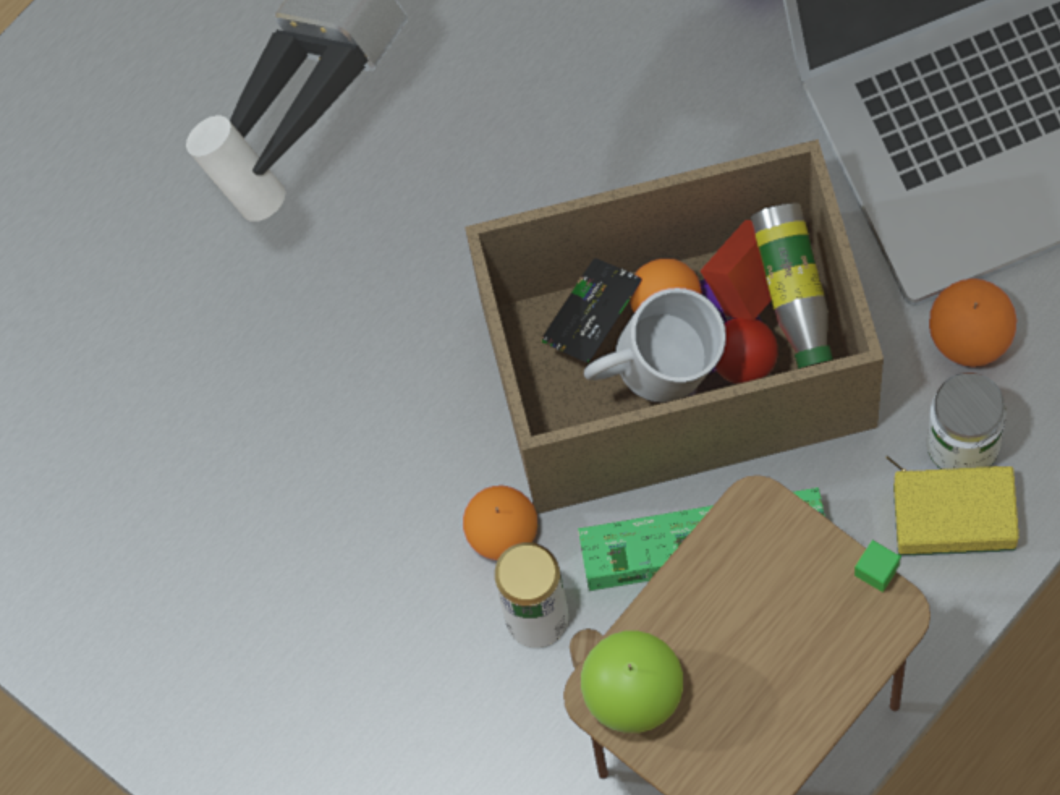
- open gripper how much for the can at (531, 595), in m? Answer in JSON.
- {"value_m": 0.05}
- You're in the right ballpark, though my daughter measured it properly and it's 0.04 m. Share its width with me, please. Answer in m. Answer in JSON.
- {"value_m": 0.04}
